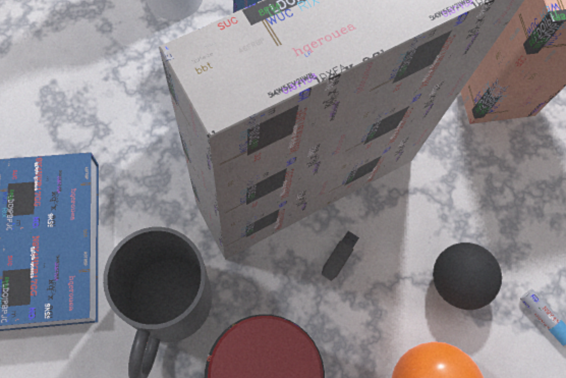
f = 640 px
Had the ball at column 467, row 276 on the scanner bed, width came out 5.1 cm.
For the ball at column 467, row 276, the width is 5.1 cm.
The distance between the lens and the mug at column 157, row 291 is 52.6 cm.
